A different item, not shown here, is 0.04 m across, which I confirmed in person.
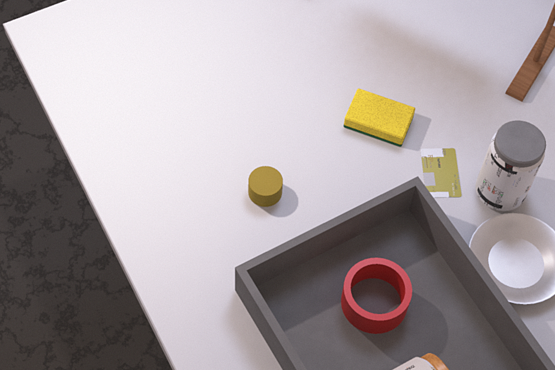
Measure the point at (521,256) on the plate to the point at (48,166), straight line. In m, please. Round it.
1.4

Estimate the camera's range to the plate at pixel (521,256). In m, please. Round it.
1.6

